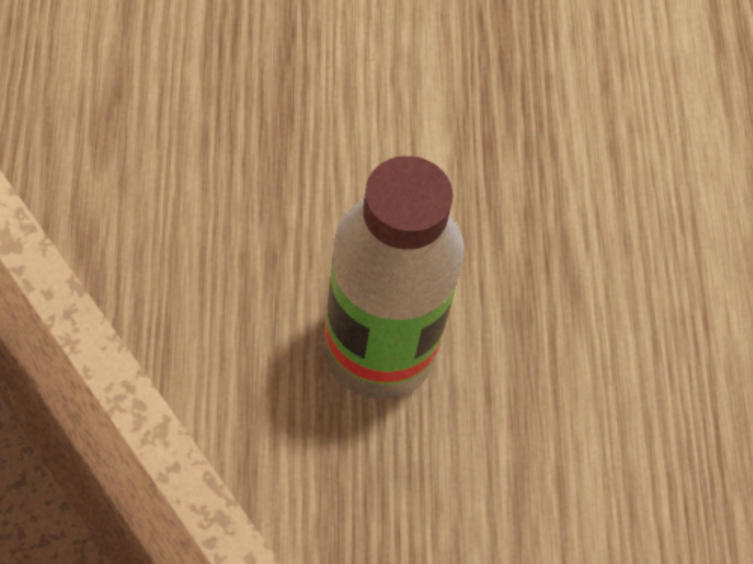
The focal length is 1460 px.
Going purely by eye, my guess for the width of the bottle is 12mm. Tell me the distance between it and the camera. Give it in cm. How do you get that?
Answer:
Actual size ~ 4.5 cm
Edges: (332, 261), (453, 293)
Size in pixels = sqrt((453 - 332)**2 + (293 - 261)**2) = 125 px
Depth = focal length * actual size / size in pixels = 1460 * 4.5 / 125 = 52.6 cm
